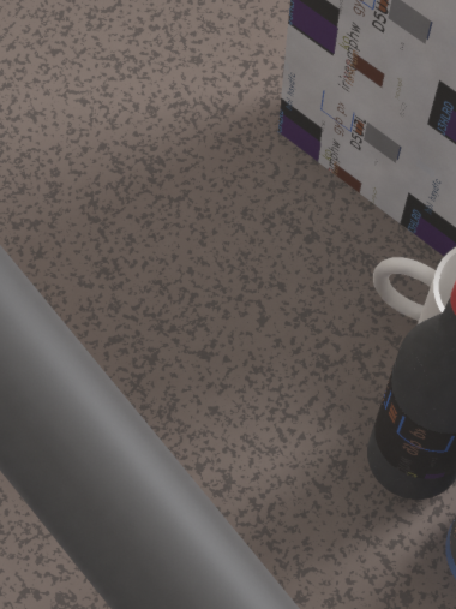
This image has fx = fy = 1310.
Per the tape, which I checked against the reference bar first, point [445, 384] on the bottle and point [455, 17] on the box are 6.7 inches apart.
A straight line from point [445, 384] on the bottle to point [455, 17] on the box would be 6.7 inches long.
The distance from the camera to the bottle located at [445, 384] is 23.1 inches.
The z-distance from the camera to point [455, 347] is 22.3 inches.
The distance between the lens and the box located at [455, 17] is 24.3 inches.
